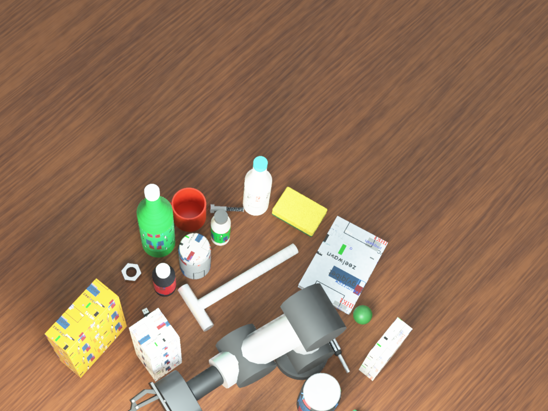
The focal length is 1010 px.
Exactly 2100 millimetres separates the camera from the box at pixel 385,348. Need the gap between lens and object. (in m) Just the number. 2.1
